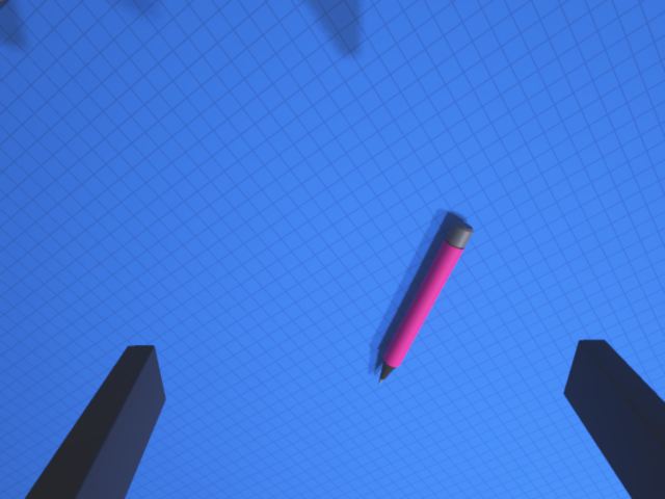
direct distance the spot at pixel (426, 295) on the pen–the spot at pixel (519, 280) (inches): 1.9
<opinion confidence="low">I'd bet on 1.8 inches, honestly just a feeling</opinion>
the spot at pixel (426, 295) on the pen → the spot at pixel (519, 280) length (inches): 1.9
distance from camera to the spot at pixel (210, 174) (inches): 8.1
